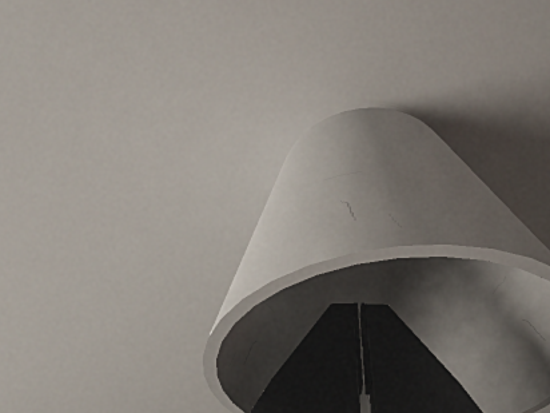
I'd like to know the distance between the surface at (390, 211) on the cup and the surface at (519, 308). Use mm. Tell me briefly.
Just about 64 mm.

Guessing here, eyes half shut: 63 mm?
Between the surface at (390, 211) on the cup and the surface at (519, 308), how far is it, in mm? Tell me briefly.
~64 mm

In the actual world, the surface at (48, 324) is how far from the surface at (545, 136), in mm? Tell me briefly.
Just about 248 mm.

